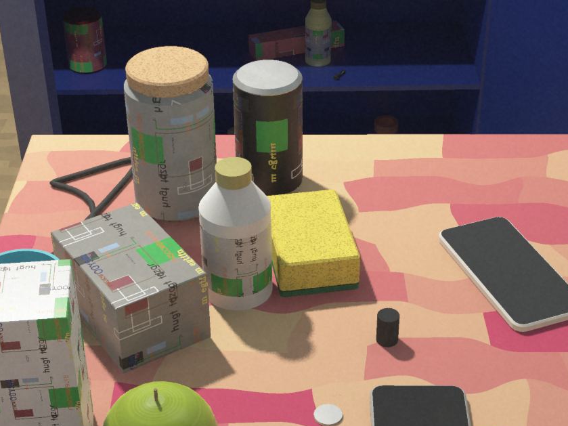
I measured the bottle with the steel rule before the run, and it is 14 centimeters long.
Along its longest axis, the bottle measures 14 centimeters.
